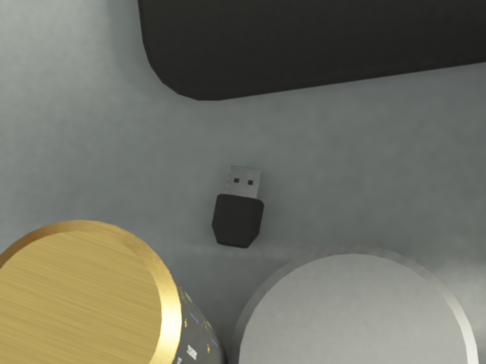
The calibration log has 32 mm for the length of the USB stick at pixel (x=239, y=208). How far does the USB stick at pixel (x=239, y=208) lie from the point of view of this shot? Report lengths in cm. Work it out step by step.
Actual size = 3.2 cm, as given
Opposite edges: (232, 246), (246, 167)
Size in pixels = sqrt((246 - 232)**2 + (246 - 167)**2) = 80 px
Focal length ~ 1100 px
Distance = focal length * actual size / size in pixels = 1100 * 3.2 / 80 = 44.0 cm
